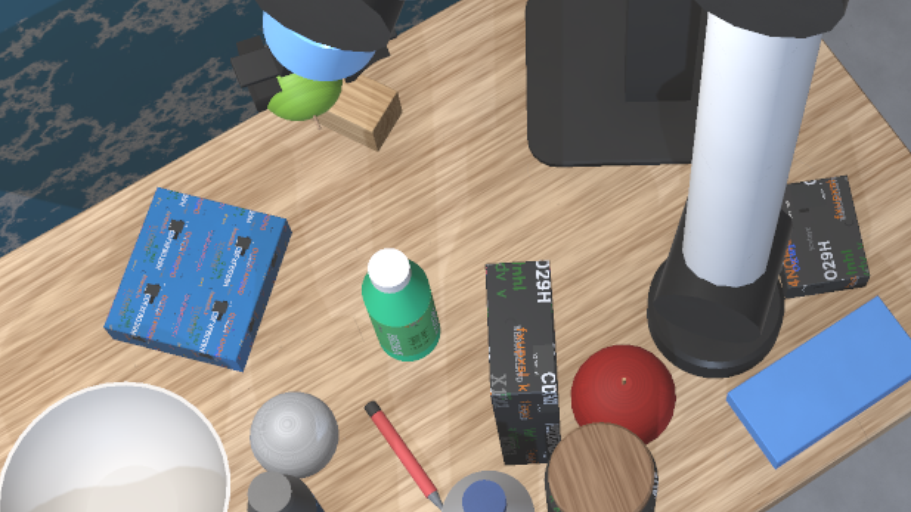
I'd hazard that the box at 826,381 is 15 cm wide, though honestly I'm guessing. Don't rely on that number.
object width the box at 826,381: 7 cm
